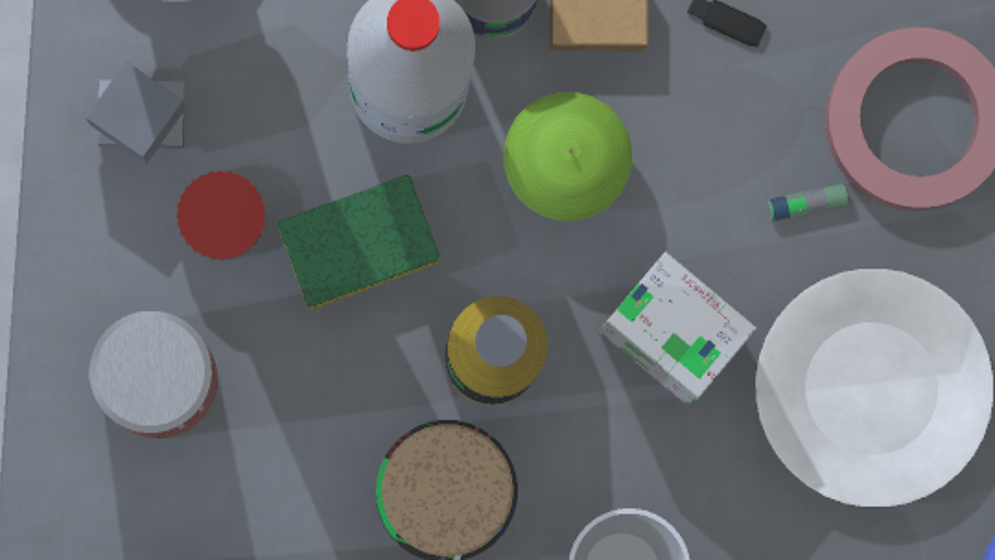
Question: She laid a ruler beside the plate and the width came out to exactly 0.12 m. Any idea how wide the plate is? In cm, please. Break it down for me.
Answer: Real size = 12.0 cm, as given
No estimate is needed, so the answer is 12.0 cm.
